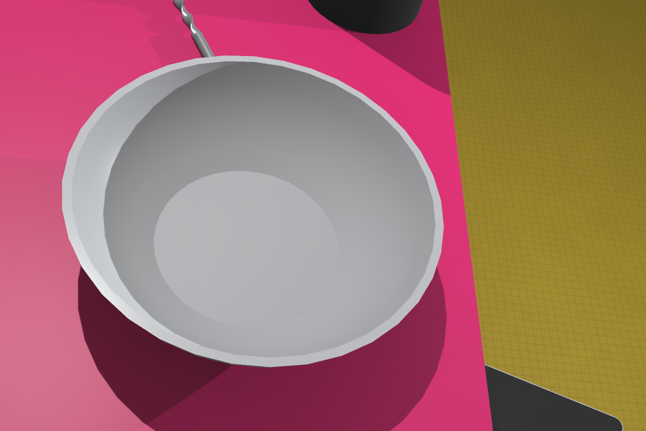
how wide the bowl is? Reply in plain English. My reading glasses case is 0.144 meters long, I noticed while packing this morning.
For the bowl, the width is 0.126 meters.
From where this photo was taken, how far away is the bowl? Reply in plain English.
Seen from the camera, the bowl lies at a depth of 0.311 meters.
